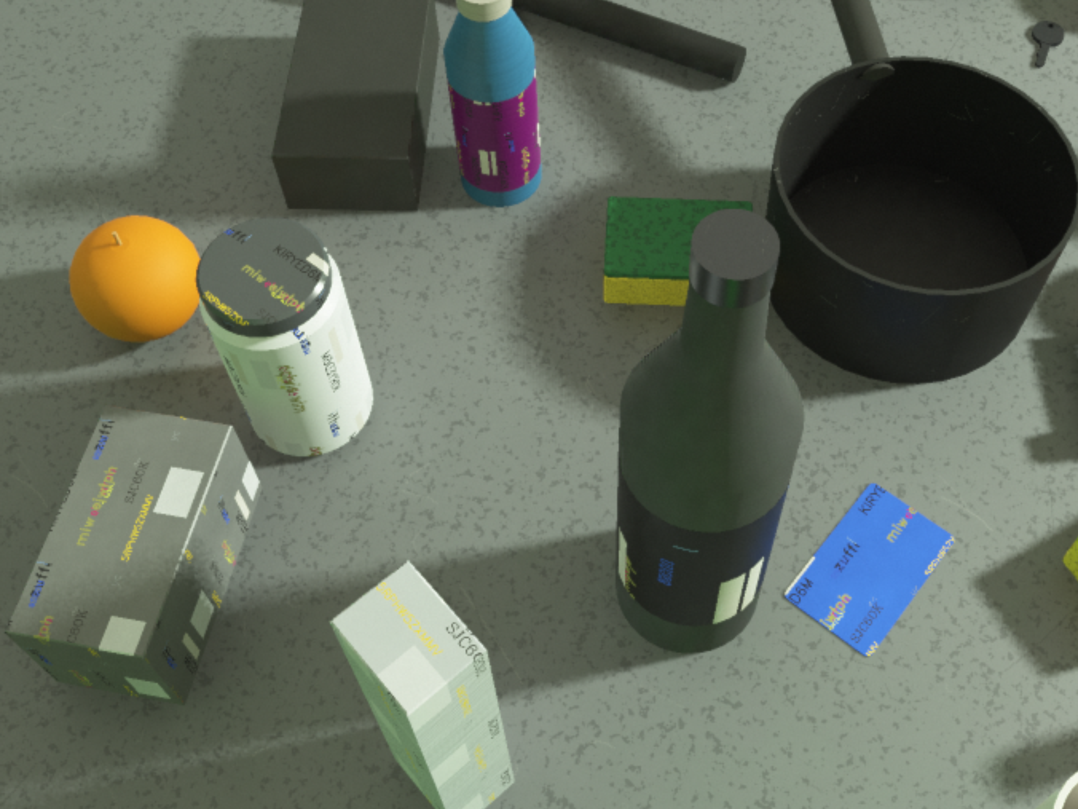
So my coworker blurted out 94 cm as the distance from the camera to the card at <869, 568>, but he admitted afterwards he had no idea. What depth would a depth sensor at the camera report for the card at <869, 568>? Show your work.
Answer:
Physical size ≈ 5.3 cm
Edges: (828, 537), (911, 597)
Size in pixels = √((911 - 828)² + (597 - 537)²) = 102 px
Focal length ≈ 1330 px
Depth = focal length × physical size / size in pixels = 1330 × 5.3 / 102 = 69.1 cm
